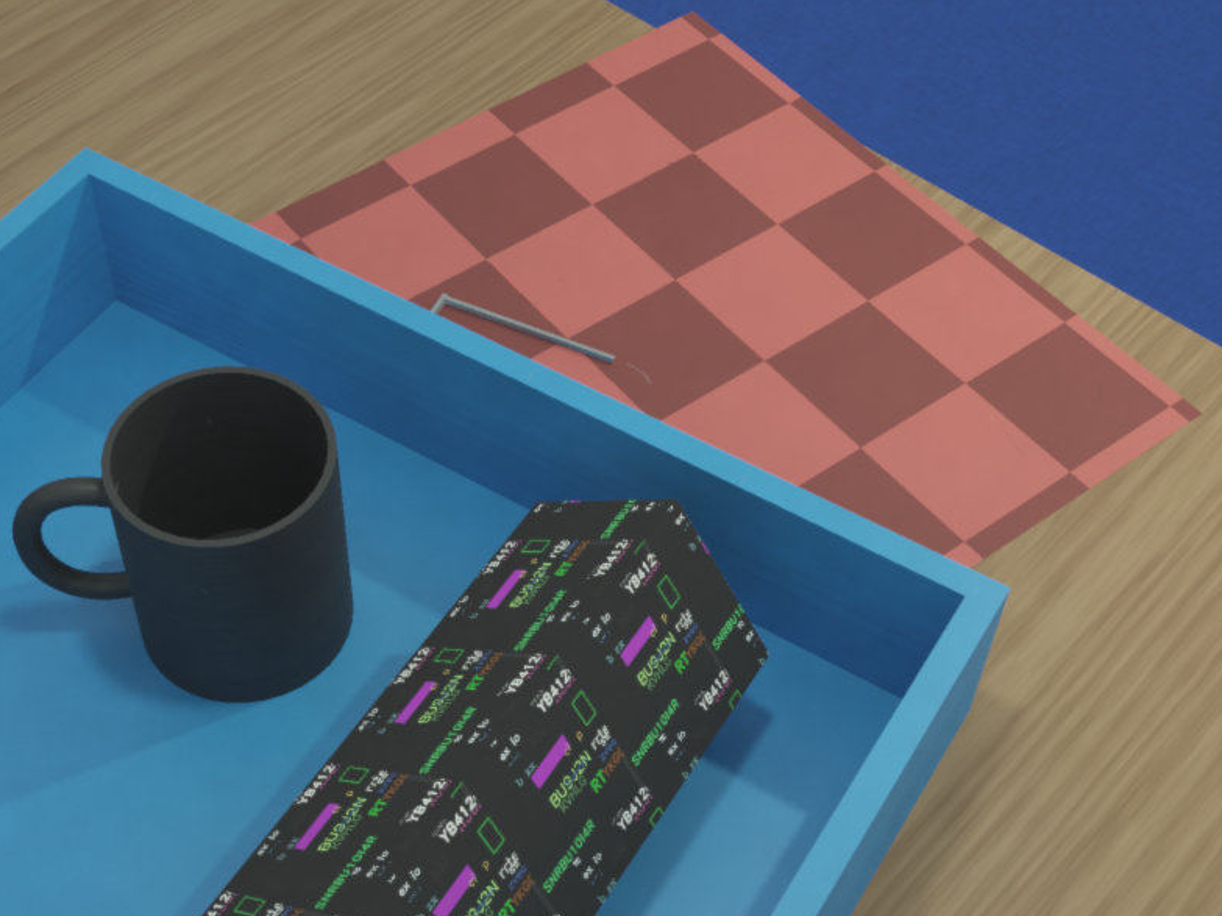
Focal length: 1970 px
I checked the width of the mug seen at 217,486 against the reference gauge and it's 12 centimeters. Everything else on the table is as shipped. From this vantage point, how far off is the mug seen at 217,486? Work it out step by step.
Physical size ≈ 12.0 cm (given)
Opposite edges: (113, 426), (338, 651)
Size in pixels = √((338 − 113)² + (651 − 426)²) = 318 px
Depth = focal length × physical size ÷ size in pixels = 1970 × 12.0 ÷ 318 = 74.3 cm
